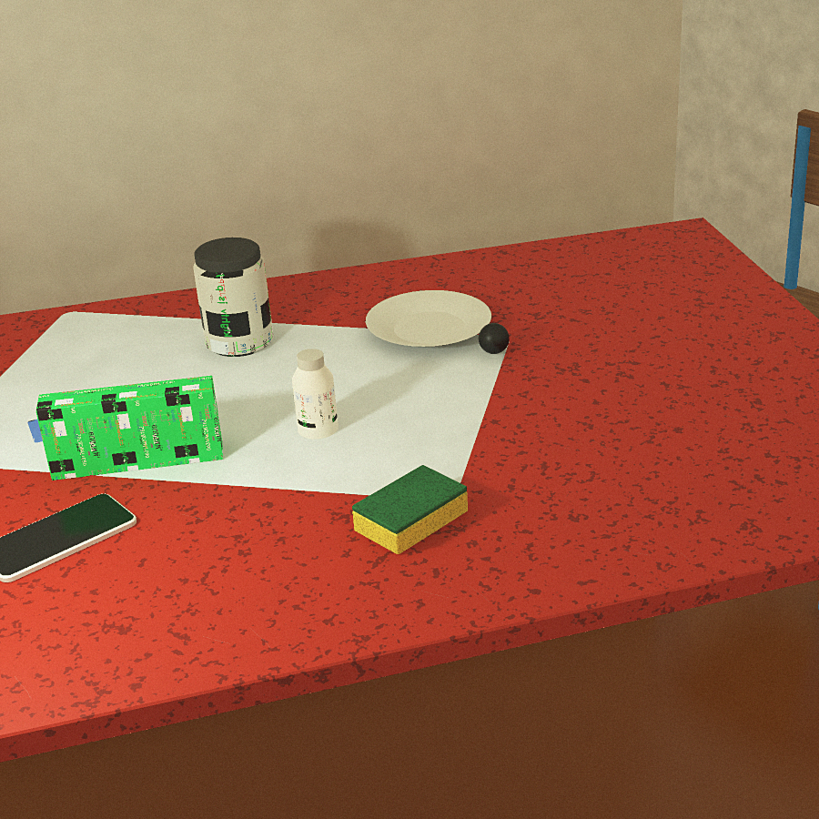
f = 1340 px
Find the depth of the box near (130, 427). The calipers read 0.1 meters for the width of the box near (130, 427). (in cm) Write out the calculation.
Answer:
True size = 10.0 cm (from the question)
Edges: (124, 385), (134, 470)
Size in pixels = √((134 - 124)² + (470 - 385)²) = 86 px
Depth = focal length · true size / size in pixels = 1340 · 10.0 / 86 = 155.8 cm
